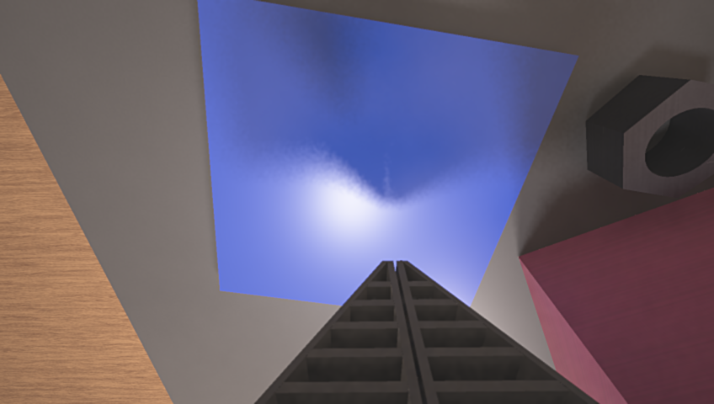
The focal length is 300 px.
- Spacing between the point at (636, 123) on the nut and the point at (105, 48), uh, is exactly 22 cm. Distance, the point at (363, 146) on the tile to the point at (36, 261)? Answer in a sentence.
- The straight-line distance between the point at (363, 146) on the tile and the point at (36, 261) is 251.3 cm.
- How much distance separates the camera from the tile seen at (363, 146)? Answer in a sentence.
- The tile seen at (363, 146) has a depth from the camera of 14 cm.
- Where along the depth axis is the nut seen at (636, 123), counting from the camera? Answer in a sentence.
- The camera sees the nut seen at (636, 123) at a depth of 11.7 cm.
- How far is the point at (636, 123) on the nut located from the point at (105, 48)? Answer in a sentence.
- As the crow flies, the point at (636, 123) on the nut to the point at (105, 48) is 22 cm.
